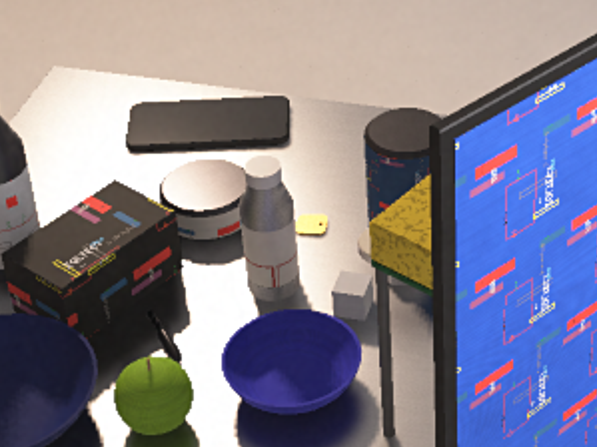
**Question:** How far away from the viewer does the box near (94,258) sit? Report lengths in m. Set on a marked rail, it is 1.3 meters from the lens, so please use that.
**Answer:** 1.3 meters from the camera.

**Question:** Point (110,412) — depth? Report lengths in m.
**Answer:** 1.25 meters from the camera.

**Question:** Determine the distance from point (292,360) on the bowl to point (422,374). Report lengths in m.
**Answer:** Straight line: 0.1 meters.

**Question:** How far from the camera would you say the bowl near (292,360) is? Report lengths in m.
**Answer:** It's 1.28 meters away.

